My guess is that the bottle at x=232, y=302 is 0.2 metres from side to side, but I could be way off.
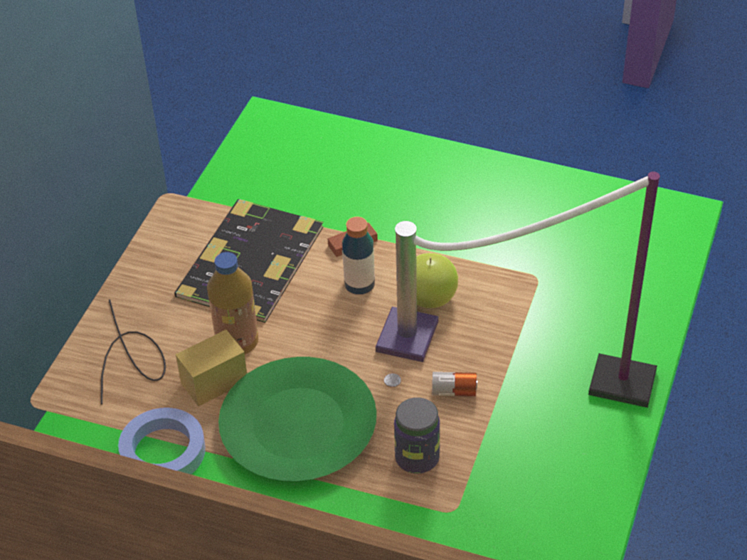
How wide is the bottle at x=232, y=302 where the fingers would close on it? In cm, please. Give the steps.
Distance from the camera ≈ 201.7 cm
Edge pixels: (210, 306), (253, 300)
Span in pixels = sqrt((253 - 210)^2 + (306 - 300)^2) = 43 px
Focal length ≈ 1470 px
Real span = distance from the camera * span in pixels / focal length = 201.7 * 43 / 1470 = 5.9 cm
